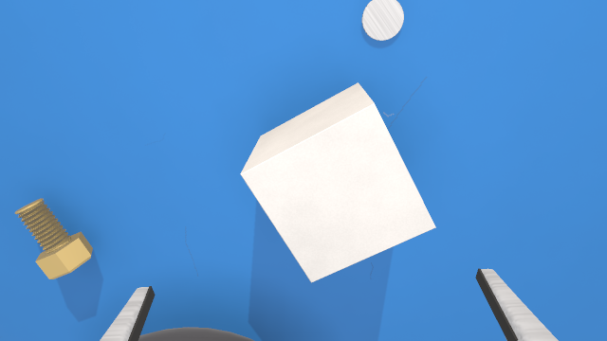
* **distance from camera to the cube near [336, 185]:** 156 millimetres.
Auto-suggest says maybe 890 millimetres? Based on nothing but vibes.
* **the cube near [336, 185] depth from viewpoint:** 156 millimetres.
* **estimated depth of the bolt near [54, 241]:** 223 millimetres.
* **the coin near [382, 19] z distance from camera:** 188 millimetres.
